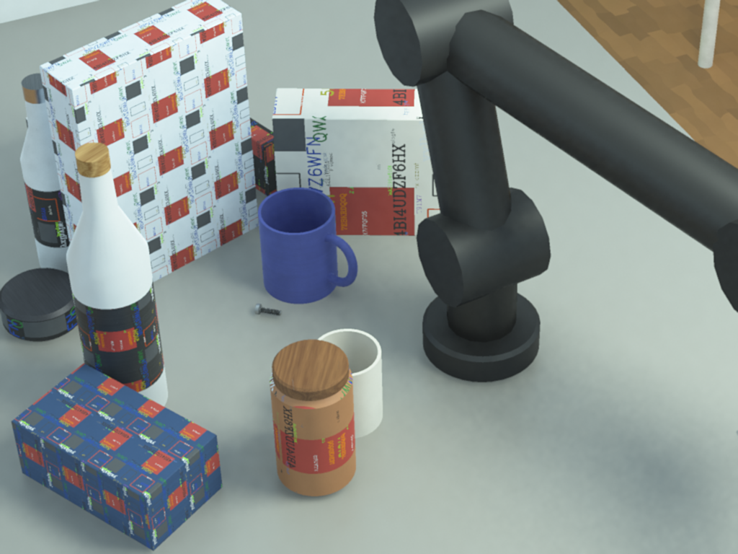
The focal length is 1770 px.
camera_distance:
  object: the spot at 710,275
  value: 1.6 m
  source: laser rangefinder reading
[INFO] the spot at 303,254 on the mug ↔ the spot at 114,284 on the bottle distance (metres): 0.2
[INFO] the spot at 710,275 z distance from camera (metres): 1.6
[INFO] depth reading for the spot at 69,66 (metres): 1.5
